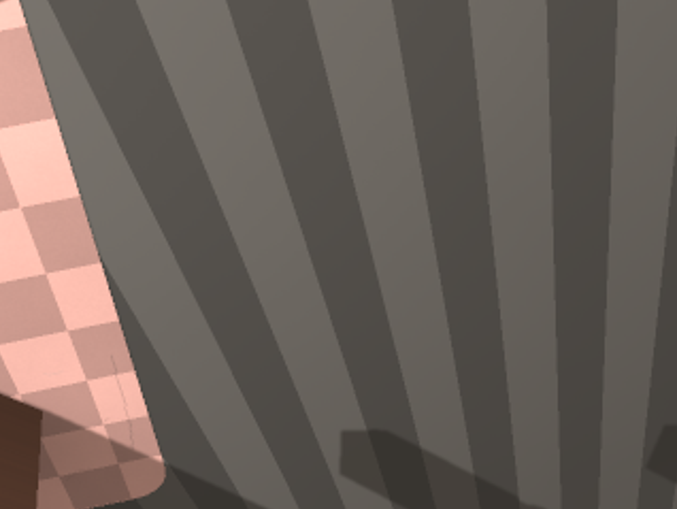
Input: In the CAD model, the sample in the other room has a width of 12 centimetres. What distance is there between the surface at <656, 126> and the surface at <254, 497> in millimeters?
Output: 167mm.
